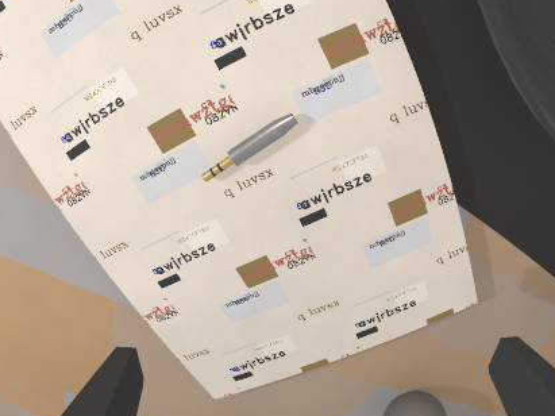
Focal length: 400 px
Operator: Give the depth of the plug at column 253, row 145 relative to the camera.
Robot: 5.7 in
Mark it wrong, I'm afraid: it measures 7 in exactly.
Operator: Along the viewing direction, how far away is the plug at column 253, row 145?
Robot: 7 in
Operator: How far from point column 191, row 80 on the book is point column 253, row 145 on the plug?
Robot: 1.6 in
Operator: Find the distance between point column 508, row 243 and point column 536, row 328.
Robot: 3.8 in
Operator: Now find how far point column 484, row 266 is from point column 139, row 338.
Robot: 9.3 in
